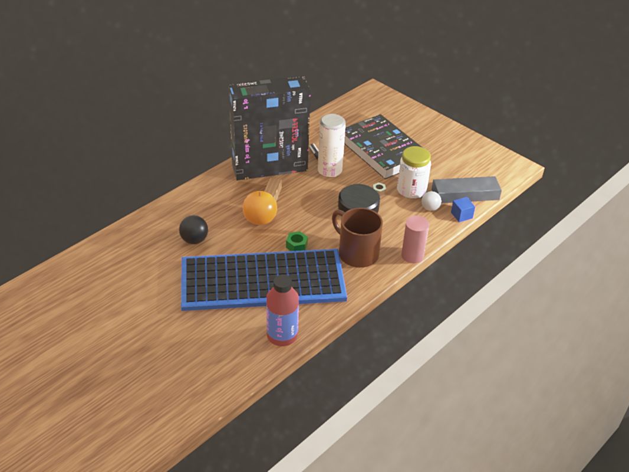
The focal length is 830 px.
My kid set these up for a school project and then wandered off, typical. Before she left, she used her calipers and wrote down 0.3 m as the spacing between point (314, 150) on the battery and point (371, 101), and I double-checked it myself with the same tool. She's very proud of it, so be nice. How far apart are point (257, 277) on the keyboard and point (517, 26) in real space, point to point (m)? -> 2.84
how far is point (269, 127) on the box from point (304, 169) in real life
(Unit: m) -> 0.16
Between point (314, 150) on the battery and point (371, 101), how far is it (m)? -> 0.3
